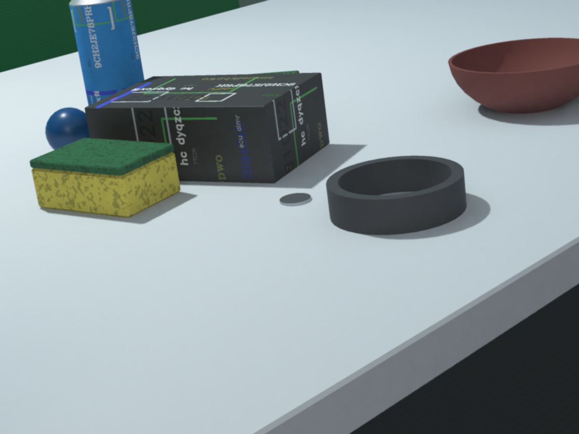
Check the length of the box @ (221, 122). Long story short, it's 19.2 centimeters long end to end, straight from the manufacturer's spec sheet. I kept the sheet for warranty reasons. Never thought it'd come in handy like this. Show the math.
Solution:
Physical size = 19.2 cm (your figure)
There's nothing to calculate: the length is 19.2 cm.
